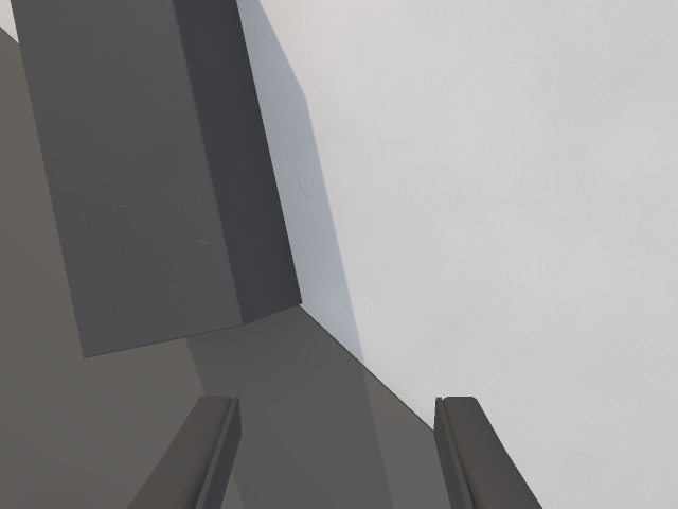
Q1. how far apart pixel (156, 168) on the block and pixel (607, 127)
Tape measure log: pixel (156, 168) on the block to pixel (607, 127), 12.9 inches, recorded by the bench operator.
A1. 12.9 inches

